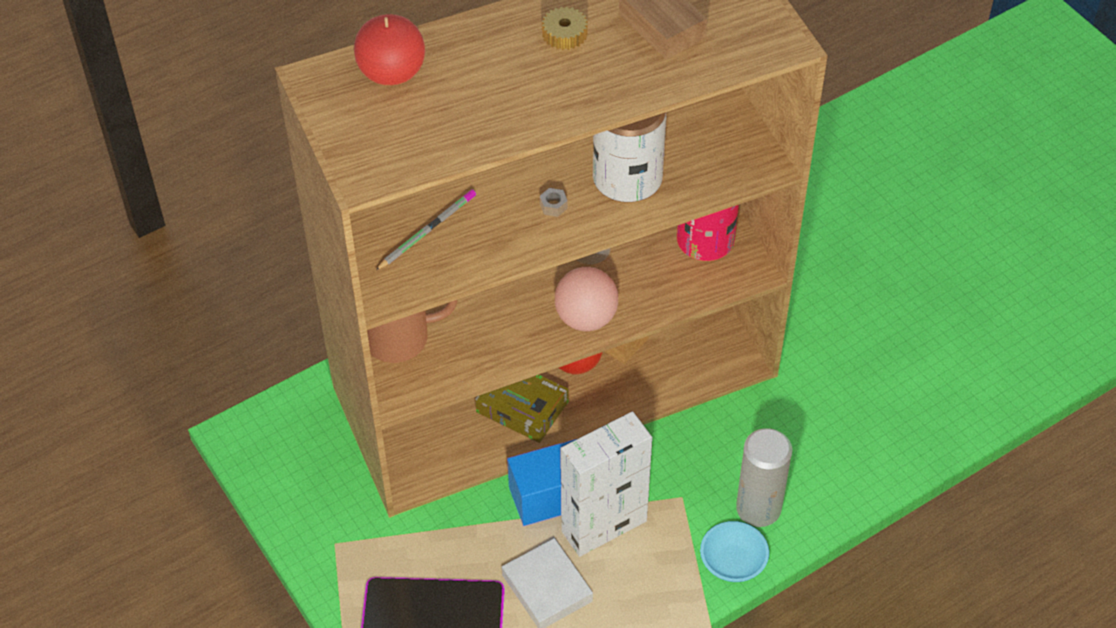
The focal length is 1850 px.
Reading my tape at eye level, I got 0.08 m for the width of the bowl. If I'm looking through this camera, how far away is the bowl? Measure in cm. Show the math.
True span ≈ 8.0 cm (from the question)
Opposite edges: (701, 551), (768, 551)
Span in pixels = 768 - 701 = 67 px
Distance from the camera = focal length · true span / span in pixels = 1850 · 8.0 / 67 = 220.9 cm
